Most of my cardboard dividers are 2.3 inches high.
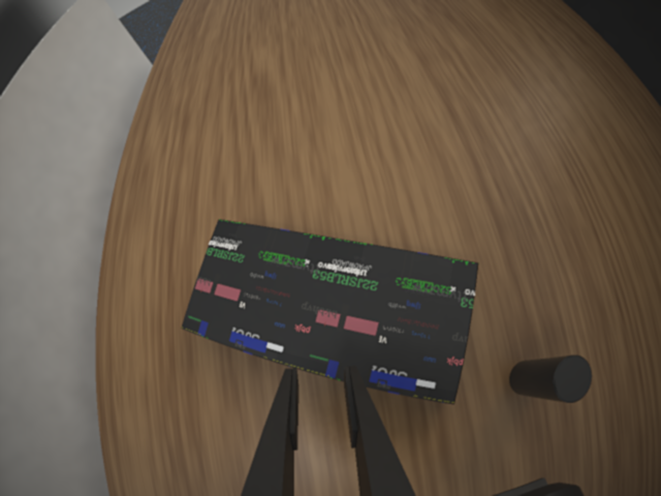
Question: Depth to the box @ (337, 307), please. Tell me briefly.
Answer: Maybe 7.1 inches.

